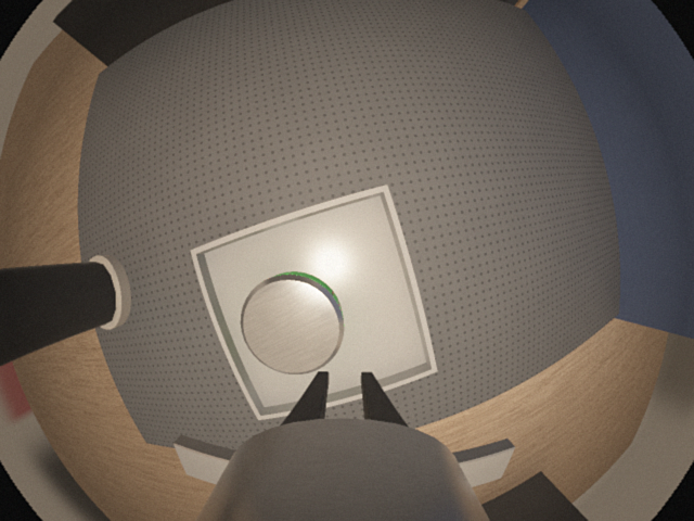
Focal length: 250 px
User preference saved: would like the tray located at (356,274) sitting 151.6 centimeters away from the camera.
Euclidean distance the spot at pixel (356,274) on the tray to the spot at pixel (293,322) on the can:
7.1 centimeters
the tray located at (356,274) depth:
22.1 centimeters
